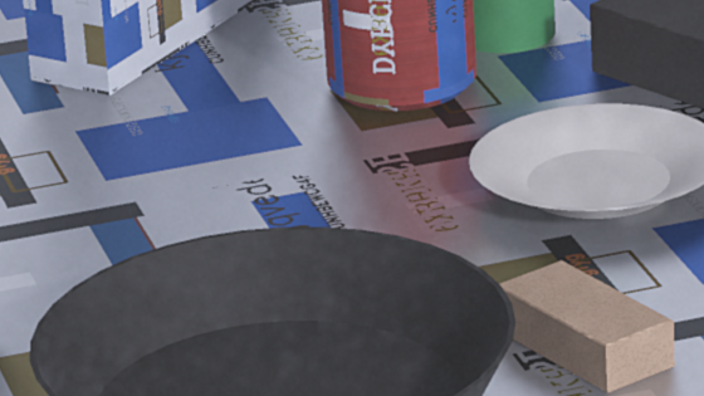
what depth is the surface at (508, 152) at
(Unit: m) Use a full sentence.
The camera sees the surface at (508, 152) at a depth of 2.25 meters.
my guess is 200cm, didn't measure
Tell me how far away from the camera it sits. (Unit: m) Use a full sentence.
The surface at (508, 152) has a depth from the camera of 2.25 meters.
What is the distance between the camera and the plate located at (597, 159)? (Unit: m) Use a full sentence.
Measured from the camera, the plate located at (597, 159) is 2.26 meters away.
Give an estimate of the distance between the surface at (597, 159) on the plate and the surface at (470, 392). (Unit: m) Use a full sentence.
The 3D distance between the surface at (597, 159) on the plate and the surface at (470, 392) comes to 0.35 meters.
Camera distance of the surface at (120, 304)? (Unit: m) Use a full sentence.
The scene depth at the surface at (120, 304) is 2.07 meters.
